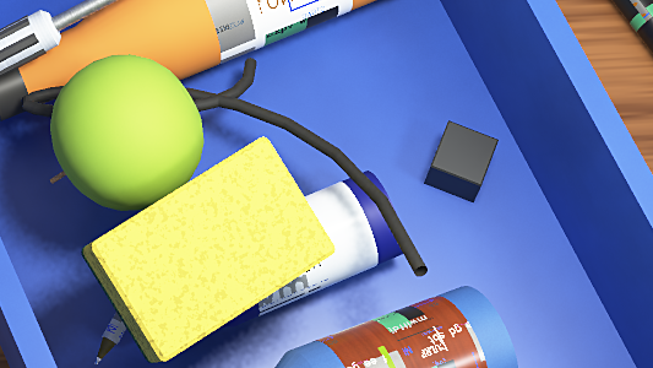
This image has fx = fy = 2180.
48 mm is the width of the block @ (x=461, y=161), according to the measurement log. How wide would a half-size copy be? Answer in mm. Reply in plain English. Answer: That would be 24 mm.
